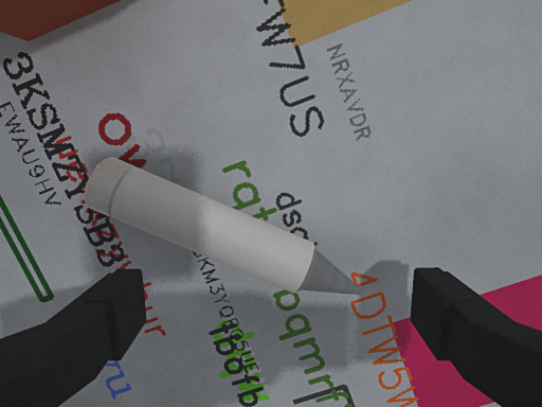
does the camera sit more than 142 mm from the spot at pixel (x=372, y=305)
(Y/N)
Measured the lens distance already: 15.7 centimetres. Y
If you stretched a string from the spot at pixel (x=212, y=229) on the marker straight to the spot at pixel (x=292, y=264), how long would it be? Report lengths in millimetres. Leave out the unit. 32
